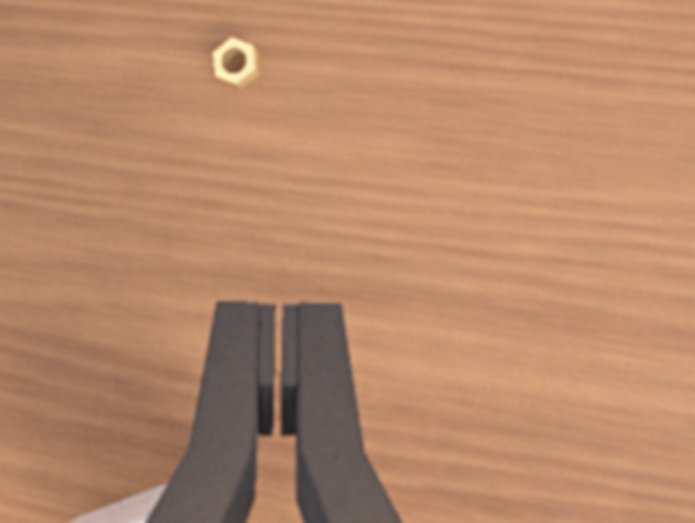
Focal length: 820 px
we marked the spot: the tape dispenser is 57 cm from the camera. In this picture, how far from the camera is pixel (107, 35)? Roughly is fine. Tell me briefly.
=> Pixel (107, 35) has a depth from the camera of 20 cm.
